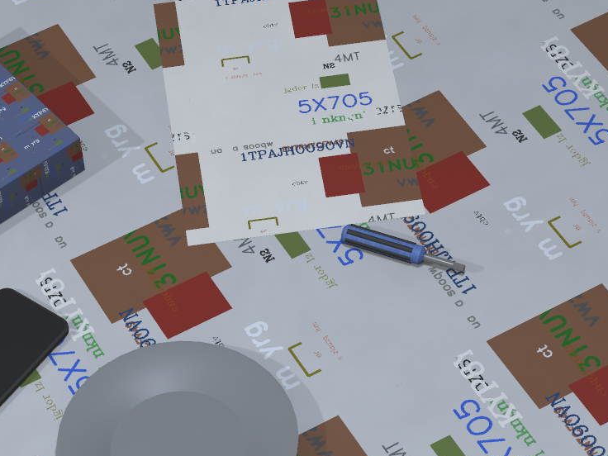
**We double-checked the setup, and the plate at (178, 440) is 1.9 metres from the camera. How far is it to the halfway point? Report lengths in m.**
0.95 metres.

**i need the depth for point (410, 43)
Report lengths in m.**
~2.17 metres.

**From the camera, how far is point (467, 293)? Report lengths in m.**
~1.99 metres.

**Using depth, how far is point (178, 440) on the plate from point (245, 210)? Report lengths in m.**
~0.25 metres.

